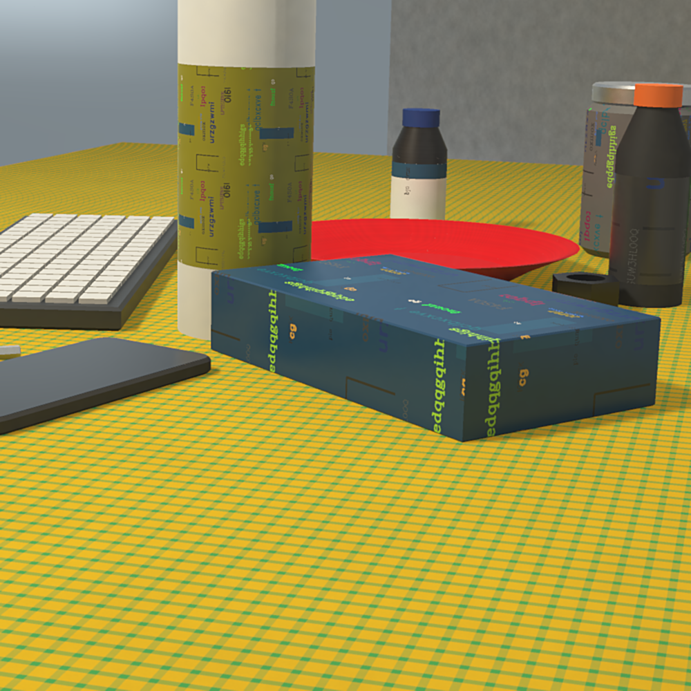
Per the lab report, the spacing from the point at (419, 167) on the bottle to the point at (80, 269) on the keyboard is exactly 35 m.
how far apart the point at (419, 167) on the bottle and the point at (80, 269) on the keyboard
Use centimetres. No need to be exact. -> About 35 centimetres, going by the photo. Is 35 m a typo?
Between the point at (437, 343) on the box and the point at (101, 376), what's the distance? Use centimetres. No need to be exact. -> around 17 centimetres
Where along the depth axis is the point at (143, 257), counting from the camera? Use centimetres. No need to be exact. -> around 102 centimetres
